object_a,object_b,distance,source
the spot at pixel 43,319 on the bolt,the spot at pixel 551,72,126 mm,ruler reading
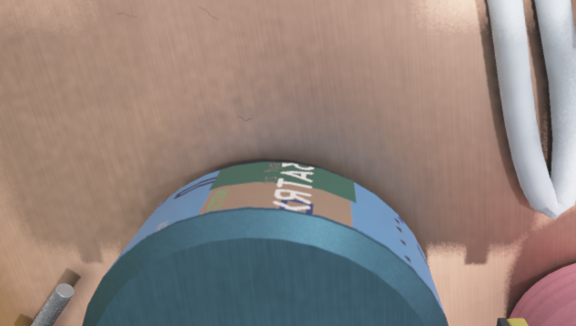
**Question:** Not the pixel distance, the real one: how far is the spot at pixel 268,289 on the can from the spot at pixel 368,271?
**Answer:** 17 mm

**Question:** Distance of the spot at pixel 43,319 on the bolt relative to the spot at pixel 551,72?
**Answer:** 126 mm

